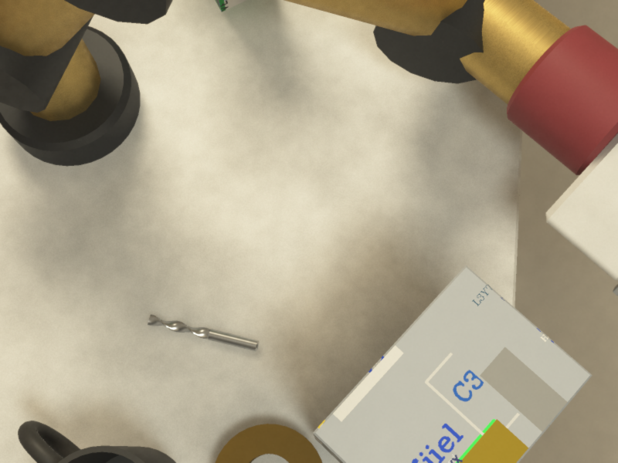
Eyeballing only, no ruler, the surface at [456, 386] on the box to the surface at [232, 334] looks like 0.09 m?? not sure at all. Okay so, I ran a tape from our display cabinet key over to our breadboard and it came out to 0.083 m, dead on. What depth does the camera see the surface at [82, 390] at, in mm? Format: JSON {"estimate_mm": 492}
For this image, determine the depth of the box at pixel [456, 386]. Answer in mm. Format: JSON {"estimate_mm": 318}
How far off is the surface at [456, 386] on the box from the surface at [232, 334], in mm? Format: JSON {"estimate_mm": 206}
